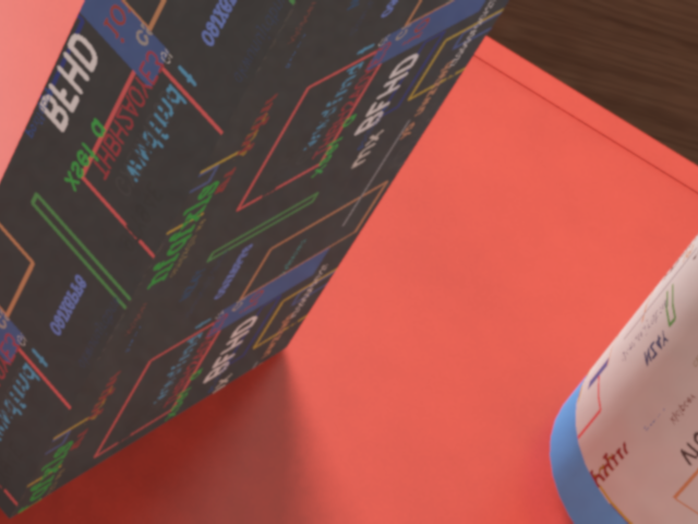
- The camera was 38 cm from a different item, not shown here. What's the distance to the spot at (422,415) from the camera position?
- 67.1 cm.
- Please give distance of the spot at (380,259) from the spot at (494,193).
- 4.6 cm.
